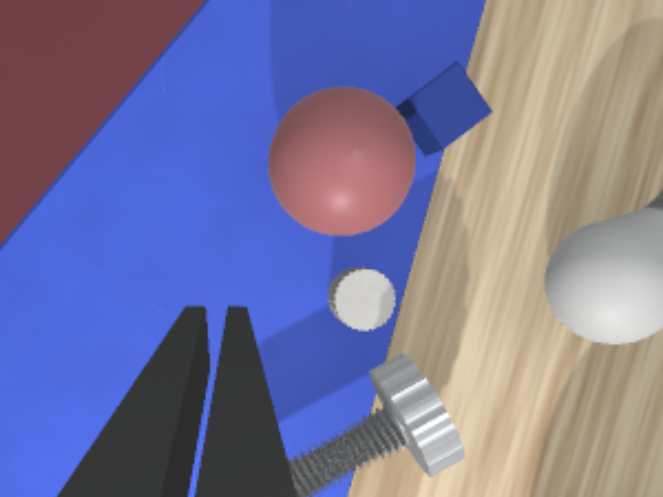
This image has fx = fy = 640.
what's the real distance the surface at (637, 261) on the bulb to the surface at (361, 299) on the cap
10.4 centimetres.

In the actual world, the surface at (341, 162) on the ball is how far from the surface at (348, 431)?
10.8 centimetres.

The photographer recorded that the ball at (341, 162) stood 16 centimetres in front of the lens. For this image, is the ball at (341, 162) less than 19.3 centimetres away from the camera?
Yes.

